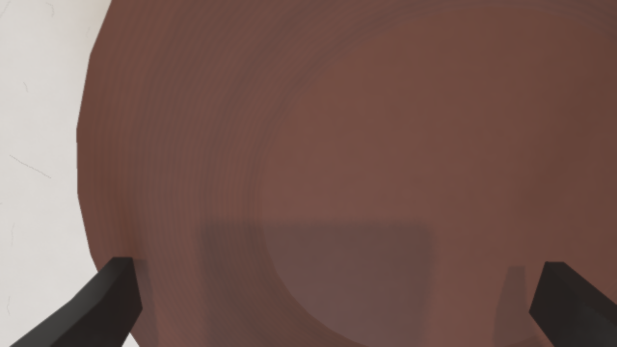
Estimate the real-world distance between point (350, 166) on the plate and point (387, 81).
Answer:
~25 mm
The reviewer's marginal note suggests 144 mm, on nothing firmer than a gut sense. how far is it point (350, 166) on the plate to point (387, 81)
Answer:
~25 mm
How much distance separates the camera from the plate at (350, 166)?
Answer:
~104 mm
